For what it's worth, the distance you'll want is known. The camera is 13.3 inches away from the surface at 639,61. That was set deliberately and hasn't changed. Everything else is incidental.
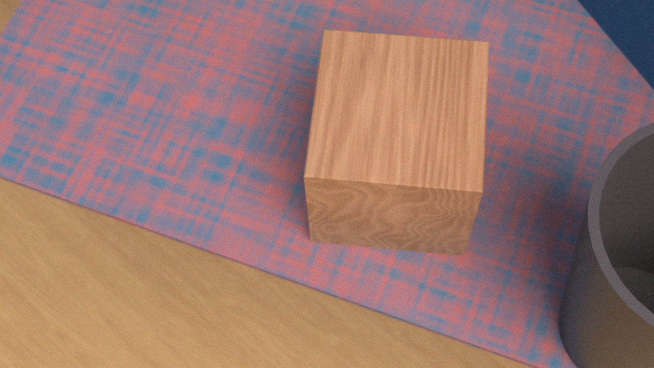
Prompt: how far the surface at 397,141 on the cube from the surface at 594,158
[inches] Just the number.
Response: 3.6

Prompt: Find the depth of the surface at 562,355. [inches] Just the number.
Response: 11.7

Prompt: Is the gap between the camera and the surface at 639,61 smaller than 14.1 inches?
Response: yes

